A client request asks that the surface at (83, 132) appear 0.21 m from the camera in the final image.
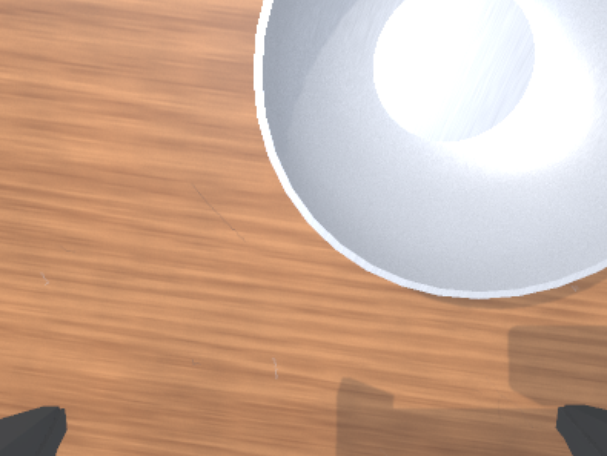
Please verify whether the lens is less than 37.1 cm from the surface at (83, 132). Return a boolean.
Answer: true
